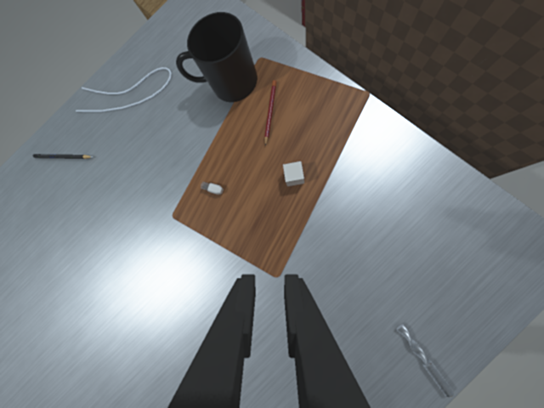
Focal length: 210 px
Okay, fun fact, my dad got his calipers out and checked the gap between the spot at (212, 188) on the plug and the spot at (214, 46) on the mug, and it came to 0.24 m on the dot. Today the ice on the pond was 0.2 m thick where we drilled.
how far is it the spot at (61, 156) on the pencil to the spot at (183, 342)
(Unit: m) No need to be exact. approximately 0.42 m
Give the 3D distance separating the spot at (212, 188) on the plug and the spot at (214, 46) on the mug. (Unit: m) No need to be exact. 0.24 m
